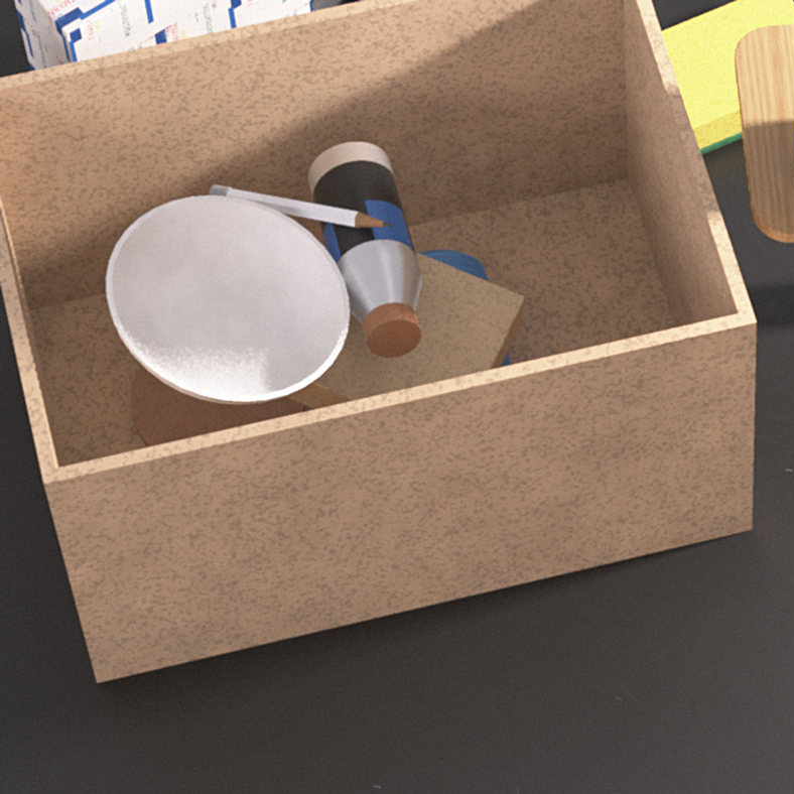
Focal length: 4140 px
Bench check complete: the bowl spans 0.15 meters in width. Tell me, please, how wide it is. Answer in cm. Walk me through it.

True size = 15.0 cm (given)
There's nothing to calculate: the width is 15.0 cm.
